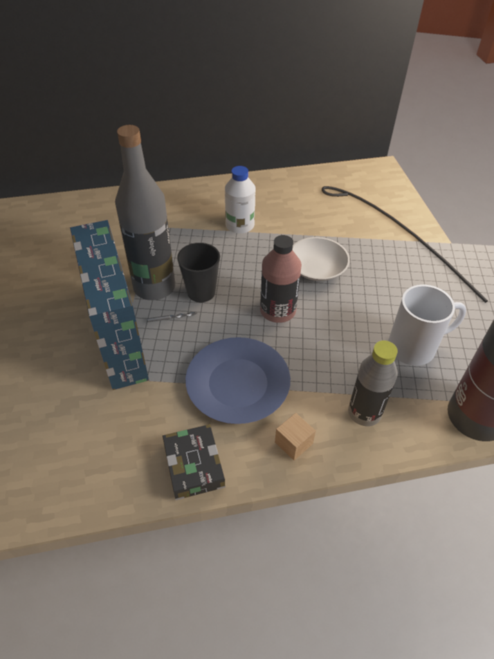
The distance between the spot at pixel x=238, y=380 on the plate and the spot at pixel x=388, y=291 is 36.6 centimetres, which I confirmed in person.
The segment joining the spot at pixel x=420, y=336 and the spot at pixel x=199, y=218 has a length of 56.6 centimetres.
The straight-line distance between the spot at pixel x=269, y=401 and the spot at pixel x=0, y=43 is 86.7 centimetres.
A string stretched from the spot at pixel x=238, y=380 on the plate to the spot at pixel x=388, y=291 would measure 36.6 centimetres.
